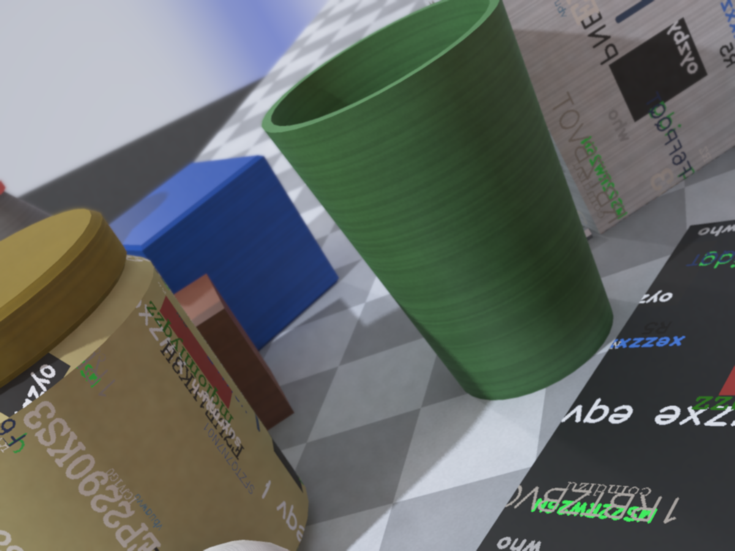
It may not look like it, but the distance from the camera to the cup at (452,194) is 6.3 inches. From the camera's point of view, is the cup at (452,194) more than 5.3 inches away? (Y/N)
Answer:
Y
